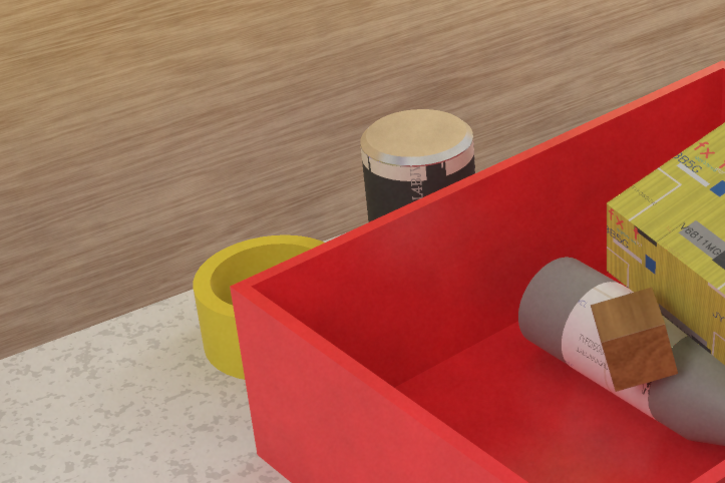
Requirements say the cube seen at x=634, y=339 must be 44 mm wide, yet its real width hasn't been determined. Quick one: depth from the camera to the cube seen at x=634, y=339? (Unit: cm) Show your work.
Actual span ≈ 3.7 cm
Edges: (602, 348), (666, 330)
Apparent span = √((666 - 602)² + (348 - 330)²) = 66 px
Focal length ≈ 1620 px
Depth = focal length · actual span / apparent span = 1620 · 3.7 / 66 = 90.8 cm
